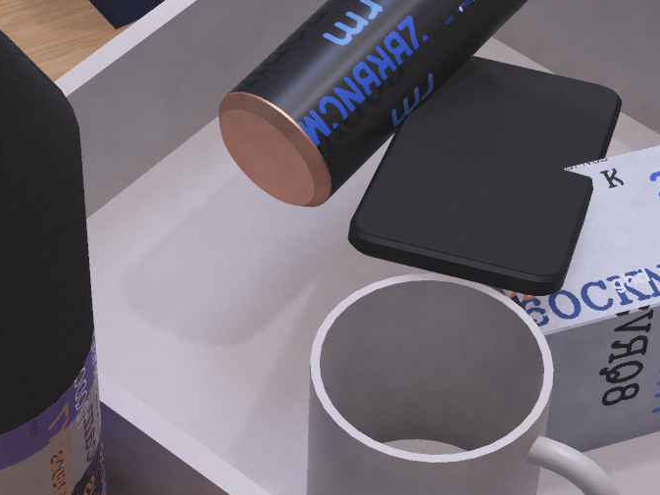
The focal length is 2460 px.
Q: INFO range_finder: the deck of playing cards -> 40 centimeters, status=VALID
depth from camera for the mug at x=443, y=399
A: 87.8 centimeters.
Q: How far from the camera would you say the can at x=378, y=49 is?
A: 89.4 centimeters.
